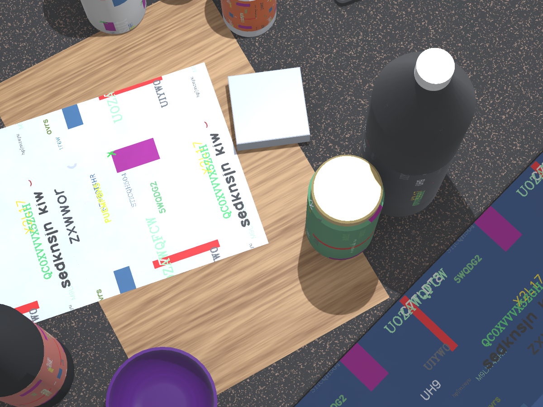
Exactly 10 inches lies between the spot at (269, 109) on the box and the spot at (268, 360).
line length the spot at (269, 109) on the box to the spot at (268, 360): 10 inches
